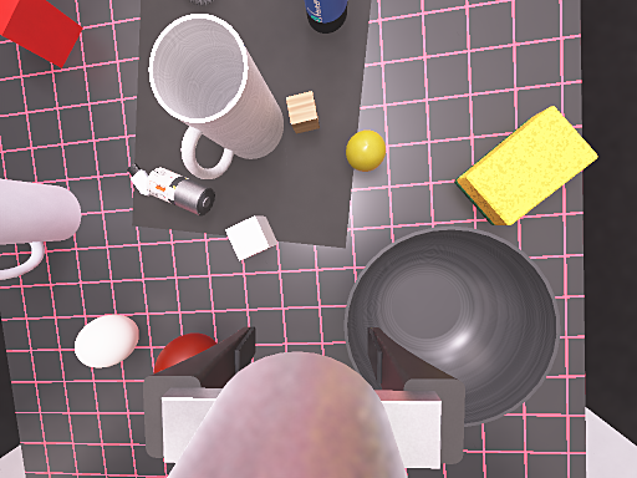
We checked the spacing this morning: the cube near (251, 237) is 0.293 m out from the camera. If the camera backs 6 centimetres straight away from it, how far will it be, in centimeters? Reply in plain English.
That would be 35.3 centimetres.

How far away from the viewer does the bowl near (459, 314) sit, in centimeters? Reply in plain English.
31 centimetres from the camera.

